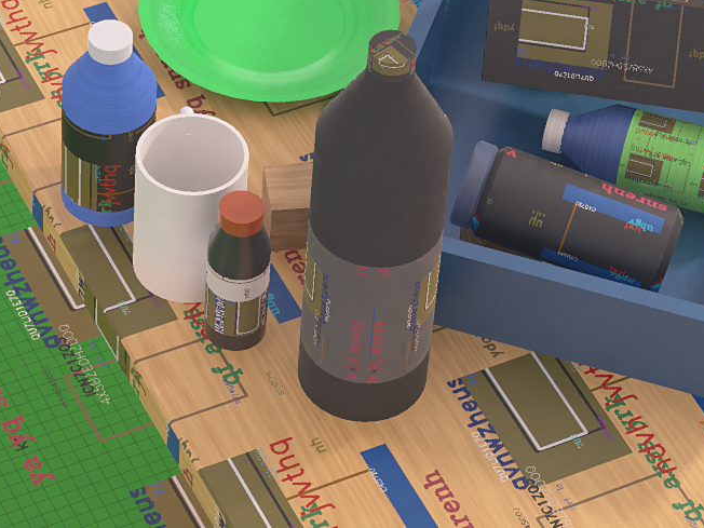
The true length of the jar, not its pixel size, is 0.15 m.
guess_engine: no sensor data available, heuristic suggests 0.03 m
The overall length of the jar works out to 0.15 m.
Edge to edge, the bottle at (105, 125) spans 0.06 m.
